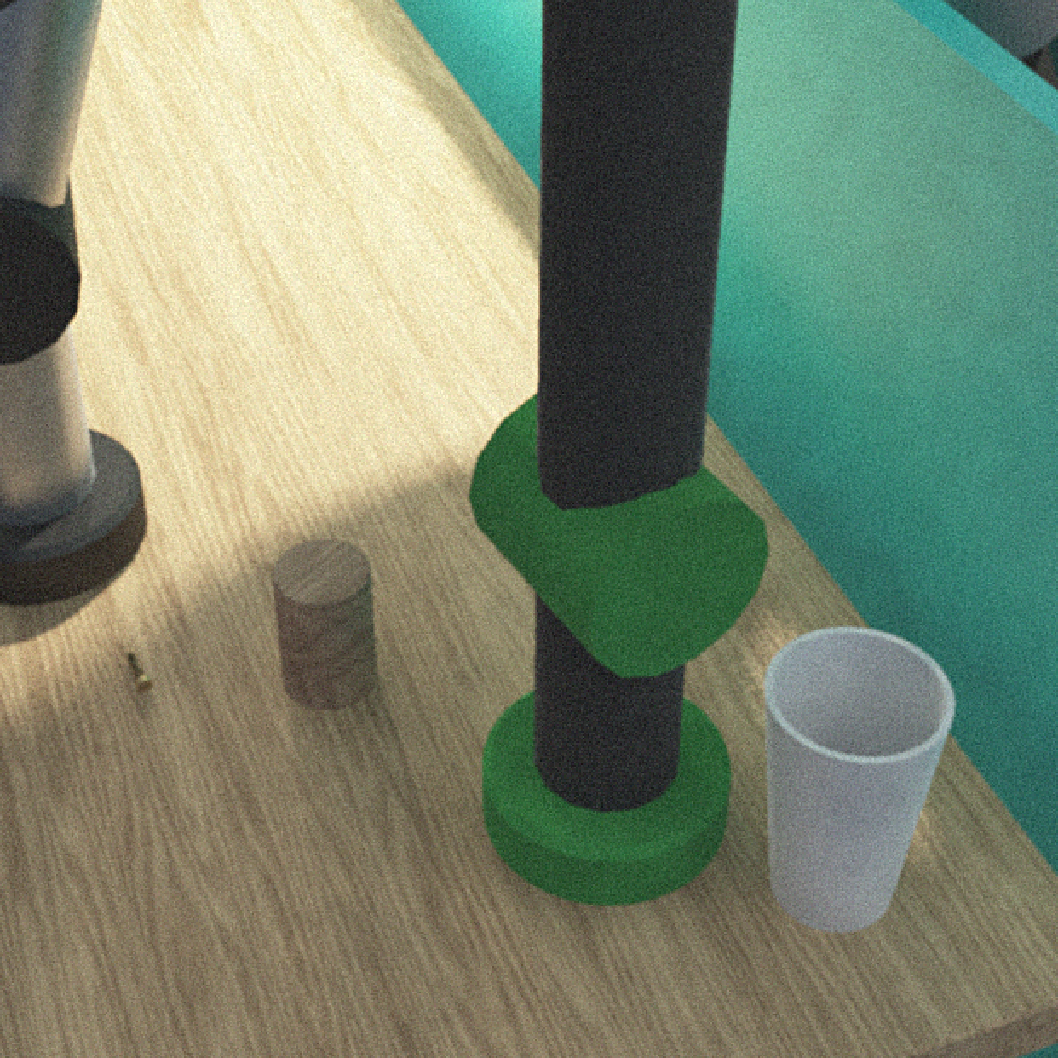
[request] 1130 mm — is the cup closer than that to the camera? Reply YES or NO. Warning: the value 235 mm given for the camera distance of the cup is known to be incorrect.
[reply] YES
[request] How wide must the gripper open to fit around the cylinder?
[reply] 42 mm
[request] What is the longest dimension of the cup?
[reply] 122 mm
